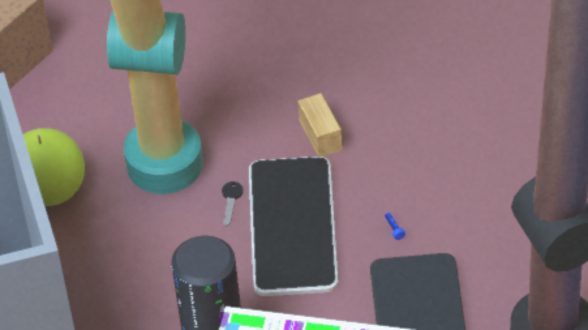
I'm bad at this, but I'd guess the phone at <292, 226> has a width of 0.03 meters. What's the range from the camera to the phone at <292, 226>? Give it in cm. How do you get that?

True size: about 7.3 cm
Endpoints: (252, 228), (333, 223)
Size in pixels = sqrt((333 - 252)^2 + (228 - 223)^2) = 81 px
Focal length: about 2480 px
Depth = focal length * true size / size in pixels = 2480 * 7.3 / 81 = 223.5 cm
